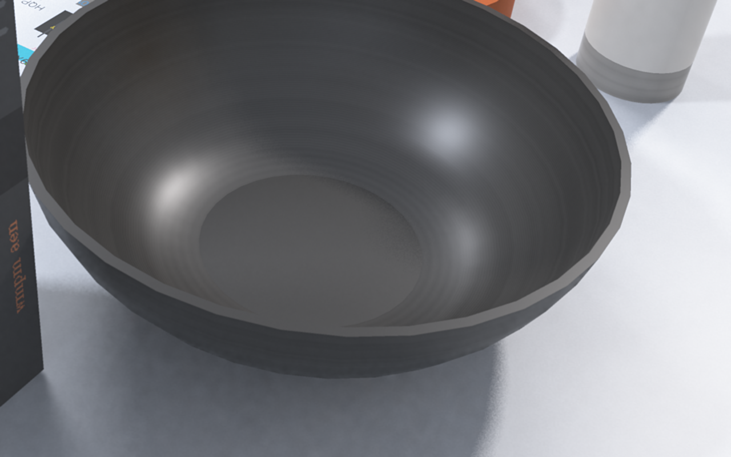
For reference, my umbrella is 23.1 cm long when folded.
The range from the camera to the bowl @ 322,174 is 39.1 cm.
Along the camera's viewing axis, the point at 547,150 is 36.8 cm out.
